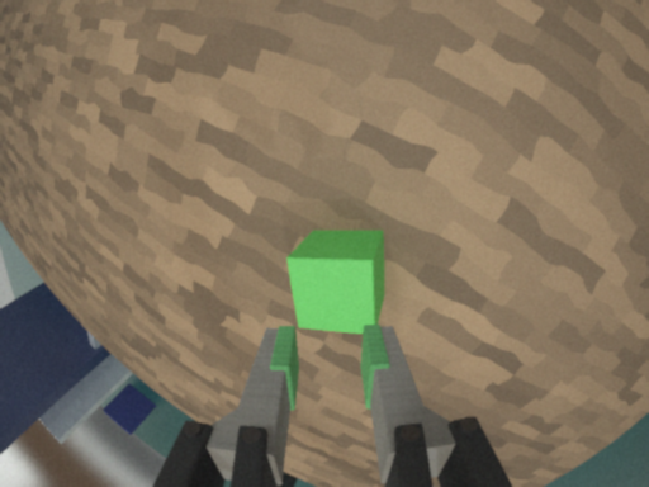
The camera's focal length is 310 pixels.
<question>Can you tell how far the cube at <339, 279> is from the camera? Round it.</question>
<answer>21cm</answer>
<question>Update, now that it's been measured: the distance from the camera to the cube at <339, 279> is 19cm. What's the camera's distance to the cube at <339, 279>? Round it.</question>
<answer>19cm</answer>
